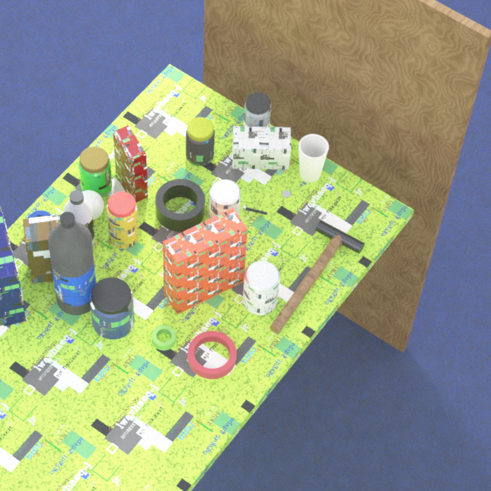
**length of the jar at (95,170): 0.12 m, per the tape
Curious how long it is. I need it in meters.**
0.12 m

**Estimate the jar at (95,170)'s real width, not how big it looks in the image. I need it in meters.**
0.08 m

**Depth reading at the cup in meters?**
3.85 m

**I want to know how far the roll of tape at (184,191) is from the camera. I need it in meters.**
3.8 m

